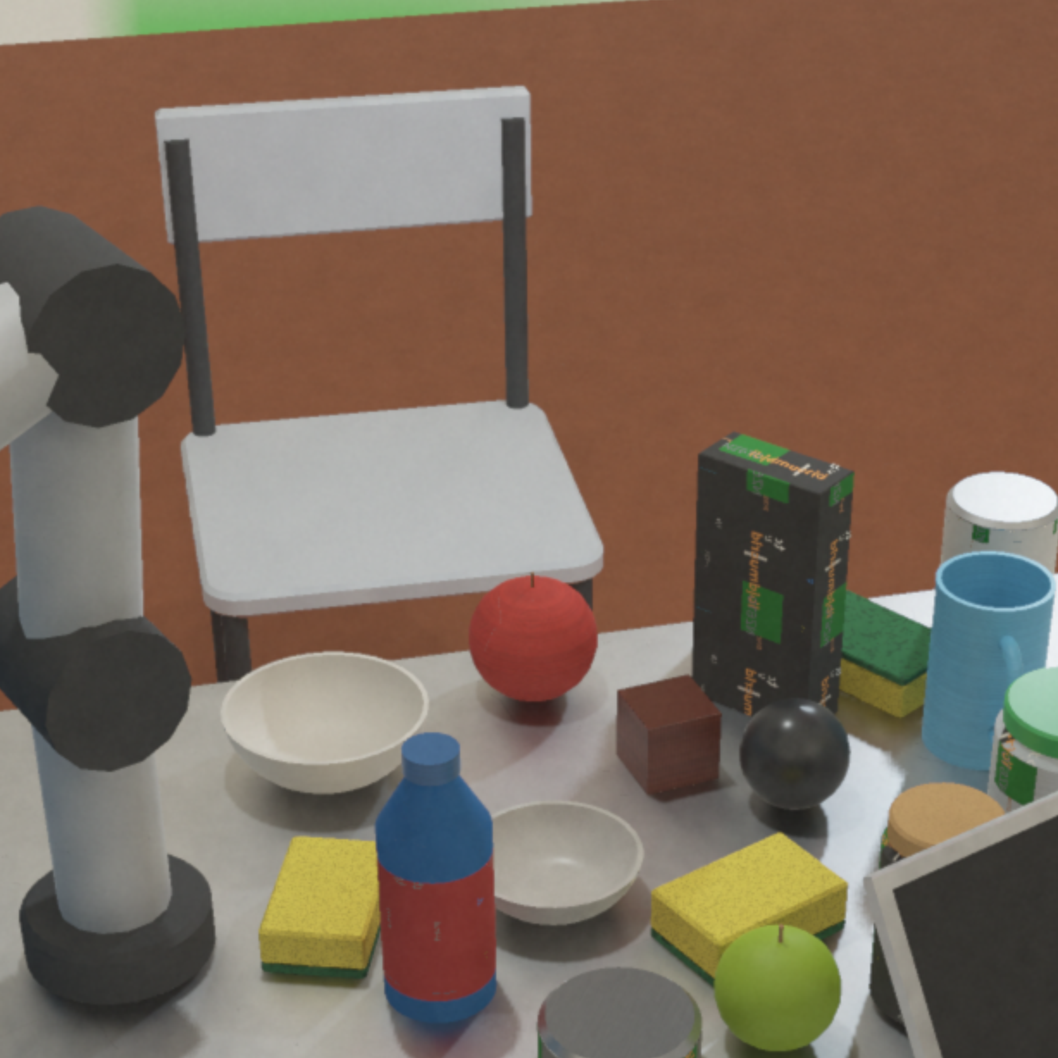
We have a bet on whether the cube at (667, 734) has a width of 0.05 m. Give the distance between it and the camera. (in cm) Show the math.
Physical size ≈ 6.7 cm
Edge pixels: (617, 745), (721, 722)
Apparent size = √((721 − 617)² + (745 − 722)²) = 107 px
Focal length ≈ 2420 px
Distance = focal length × physical size ÷ apparent size = 2420 × 6.7 ÷ 107 = 151.5 cm
